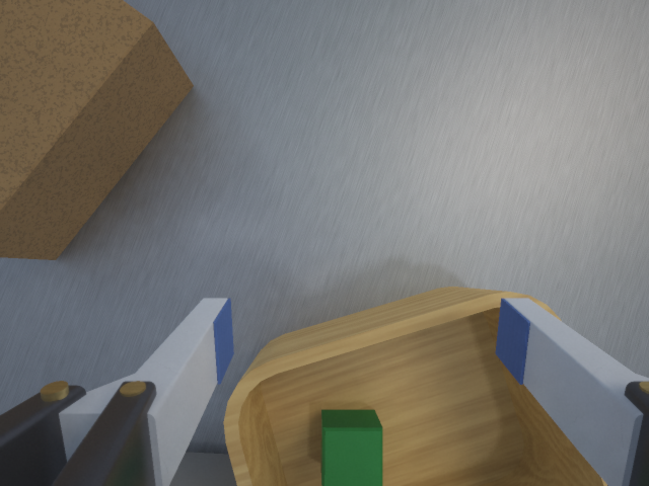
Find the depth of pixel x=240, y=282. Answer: 217 mm
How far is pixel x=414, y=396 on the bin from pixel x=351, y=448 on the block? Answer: 46 mm
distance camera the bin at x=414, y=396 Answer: 212 mm
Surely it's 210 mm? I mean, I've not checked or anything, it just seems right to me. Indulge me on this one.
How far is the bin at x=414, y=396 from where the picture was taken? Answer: 212 mm
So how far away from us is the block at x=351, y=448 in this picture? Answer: 183 mm
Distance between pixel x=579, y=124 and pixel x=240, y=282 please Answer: 204 mm
